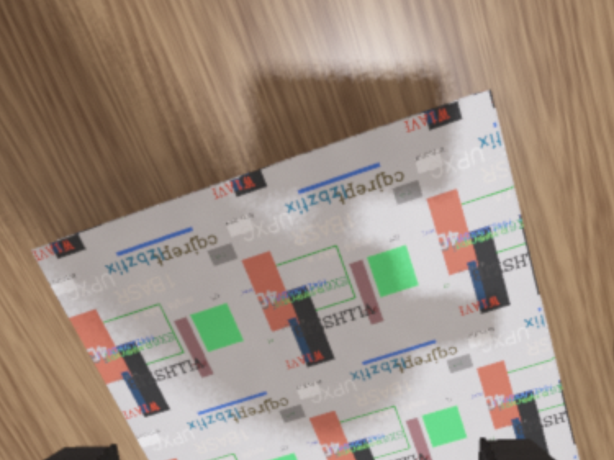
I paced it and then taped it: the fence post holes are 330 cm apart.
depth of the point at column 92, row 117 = 17.2 cm.
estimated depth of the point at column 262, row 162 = 16.9 cm.
